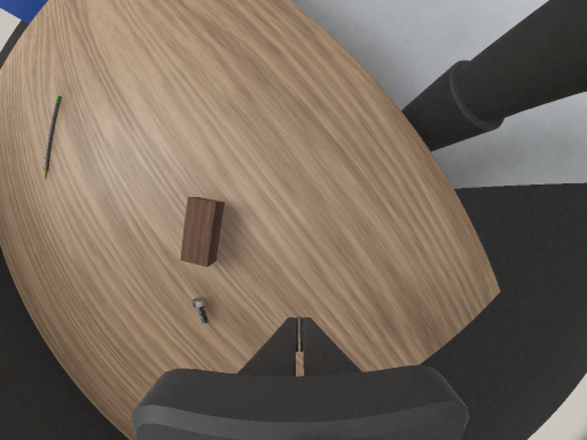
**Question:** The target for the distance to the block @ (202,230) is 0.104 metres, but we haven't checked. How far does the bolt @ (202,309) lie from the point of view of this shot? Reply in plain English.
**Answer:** 0.237 metres or so.

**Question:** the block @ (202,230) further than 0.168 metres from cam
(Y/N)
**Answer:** Y

